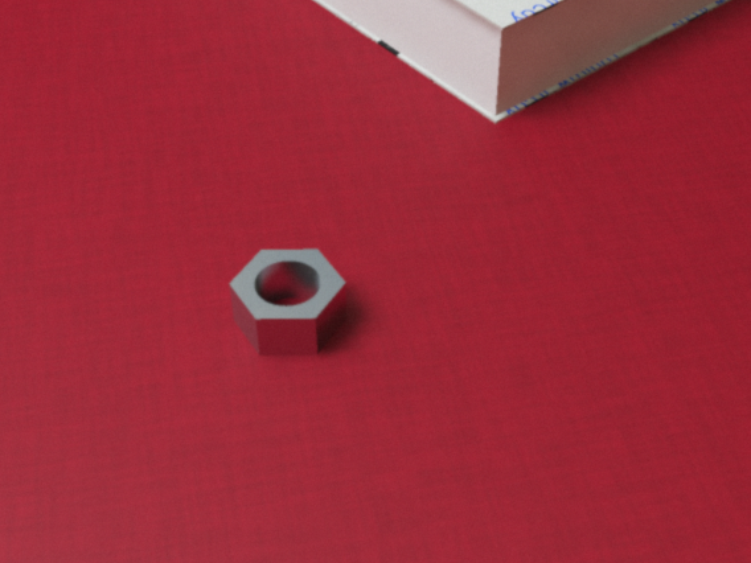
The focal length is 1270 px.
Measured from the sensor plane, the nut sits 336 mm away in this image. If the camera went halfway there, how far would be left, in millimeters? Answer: 168 mm
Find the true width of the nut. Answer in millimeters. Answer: ~29 mm
